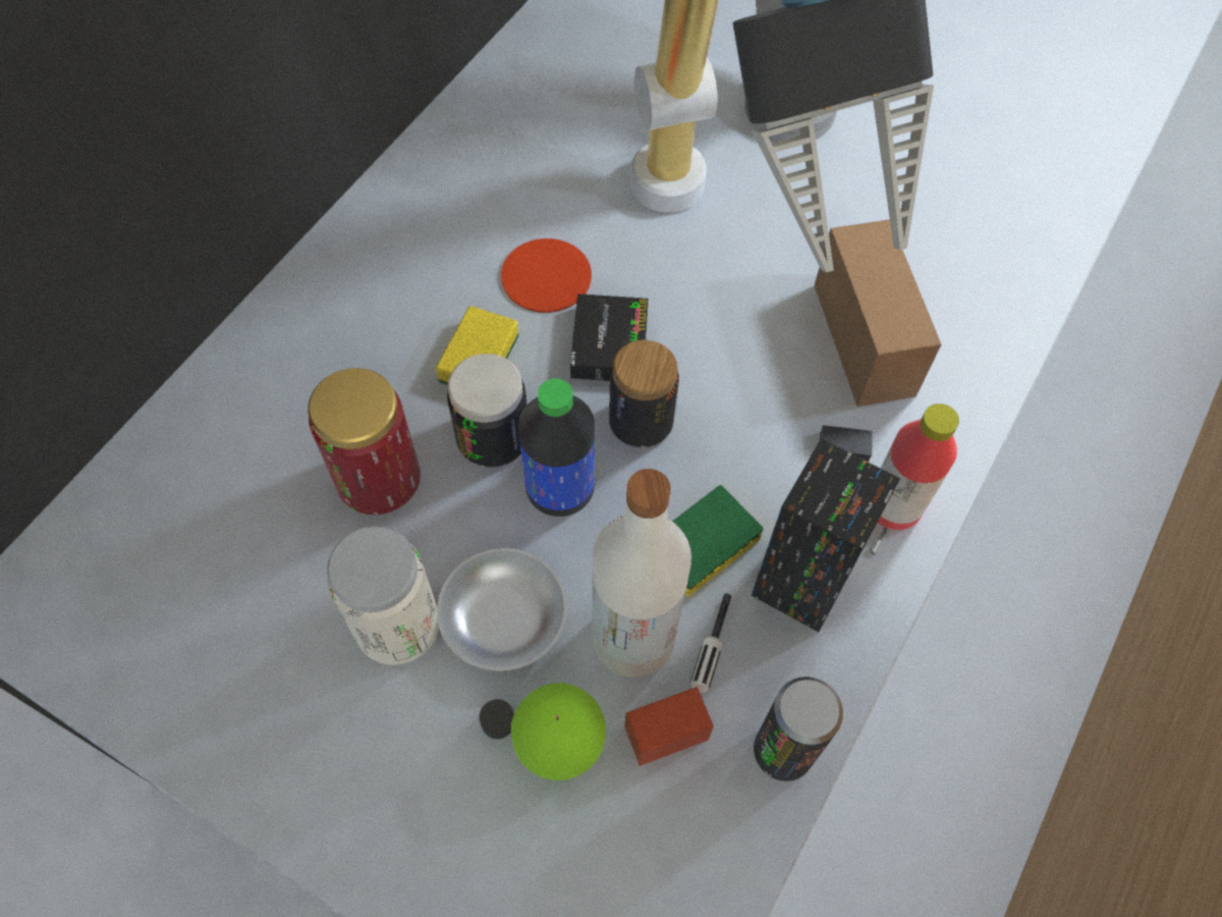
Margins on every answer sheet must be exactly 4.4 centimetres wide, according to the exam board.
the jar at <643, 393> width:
6.2 centimetres
